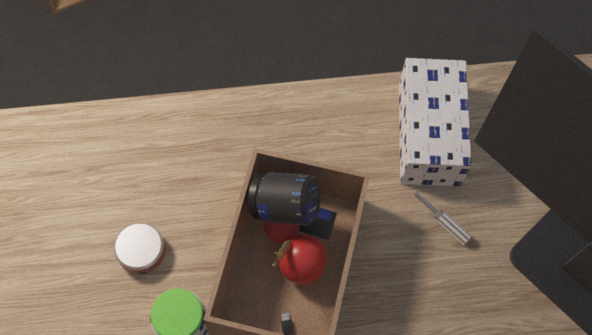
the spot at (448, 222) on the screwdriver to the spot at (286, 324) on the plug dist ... 335 millimeters
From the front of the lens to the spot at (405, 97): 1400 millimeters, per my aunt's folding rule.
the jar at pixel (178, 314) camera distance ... 1195 millimeters
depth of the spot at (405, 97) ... 1400 millimeters
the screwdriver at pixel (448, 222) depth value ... 1366 millimeters
